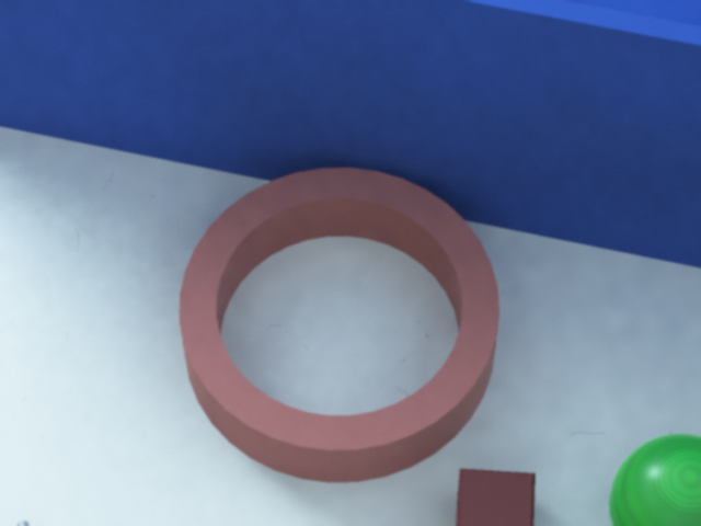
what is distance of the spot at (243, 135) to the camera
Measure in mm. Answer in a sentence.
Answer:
The spot at (243, 135) sits about 720 mm away.
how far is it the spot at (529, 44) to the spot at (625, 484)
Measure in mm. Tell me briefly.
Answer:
Around 130 mm, point to point.
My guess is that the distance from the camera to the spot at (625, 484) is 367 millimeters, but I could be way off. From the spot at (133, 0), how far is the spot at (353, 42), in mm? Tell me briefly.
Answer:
Estimated: 67 mm.
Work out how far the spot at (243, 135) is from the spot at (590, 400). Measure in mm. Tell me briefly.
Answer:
Just about 139 mm.
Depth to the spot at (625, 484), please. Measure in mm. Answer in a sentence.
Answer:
The spot at (625, 484) sits about 651 mm away.
